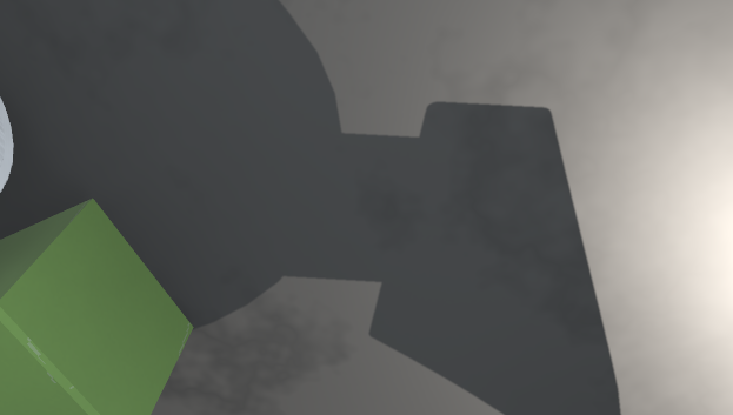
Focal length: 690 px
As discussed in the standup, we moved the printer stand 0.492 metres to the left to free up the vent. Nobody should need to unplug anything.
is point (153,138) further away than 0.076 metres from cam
Yes.

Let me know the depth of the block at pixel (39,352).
Estimated at 0.09 metres.

